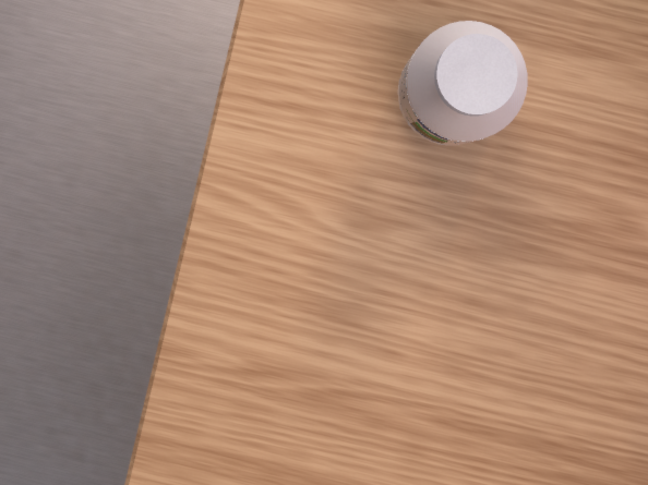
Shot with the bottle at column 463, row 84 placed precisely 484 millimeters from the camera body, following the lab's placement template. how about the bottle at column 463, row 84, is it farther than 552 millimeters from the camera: Nope
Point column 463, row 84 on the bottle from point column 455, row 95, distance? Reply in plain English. It comes to 4 millimeters.
